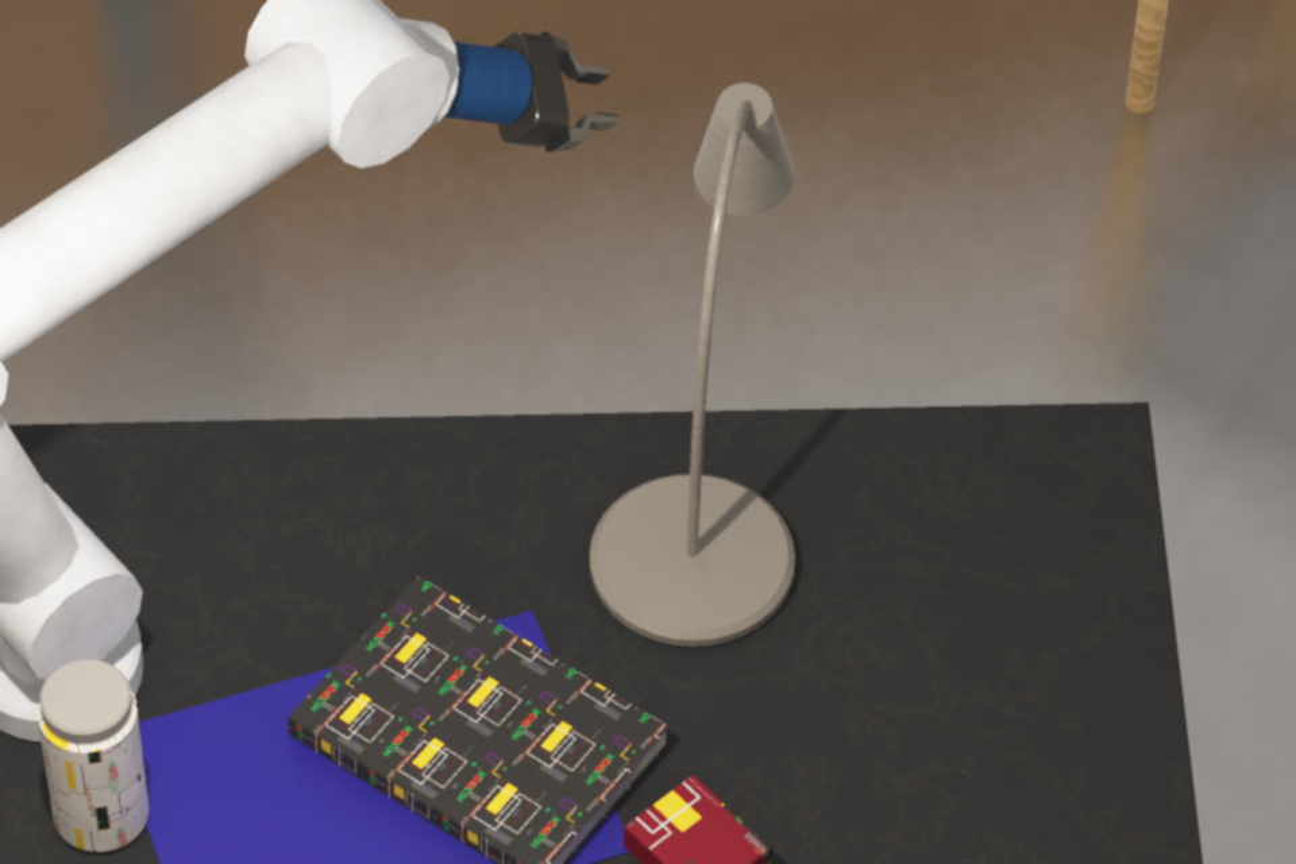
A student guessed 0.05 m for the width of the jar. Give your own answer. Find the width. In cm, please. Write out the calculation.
Distance from the camera: about 356.5 cm
Edge pixels: (45, 762), (140, 748)
Apparent span = sqrt((140 - 45)^2 + (762 - 748)^2) = 96 px
Focal length: about 5090 px
Physical span = distance from the camera * apparent span / focal length = 356.5 * 96 / 5090 = 6.7 cm
